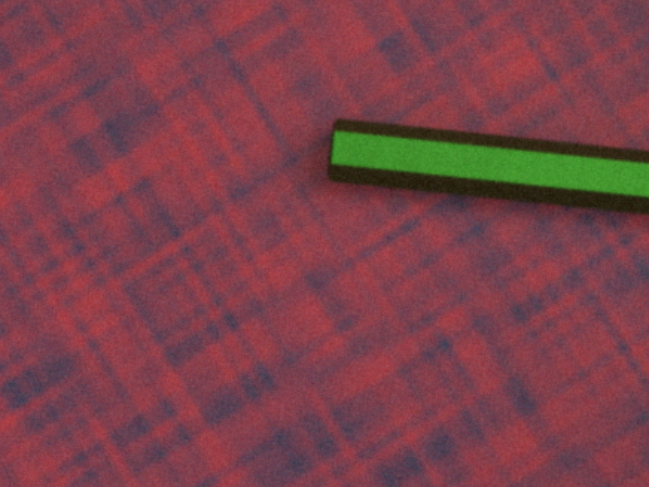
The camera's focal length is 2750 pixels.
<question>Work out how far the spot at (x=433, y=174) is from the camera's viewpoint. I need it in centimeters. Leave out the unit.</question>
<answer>33.3</answer>
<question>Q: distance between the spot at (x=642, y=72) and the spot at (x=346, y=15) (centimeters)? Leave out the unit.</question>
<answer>3.7</answer>
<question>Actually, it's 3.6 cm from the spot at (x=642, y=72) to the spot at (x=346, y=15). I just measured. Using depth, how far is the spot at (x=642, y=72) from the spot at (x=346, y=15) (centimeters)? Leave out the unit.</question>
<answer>3.6</answer>
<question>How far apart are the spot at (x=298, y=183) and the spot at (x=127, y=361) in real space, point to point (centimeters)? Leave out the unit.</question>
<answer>2.9</answer>
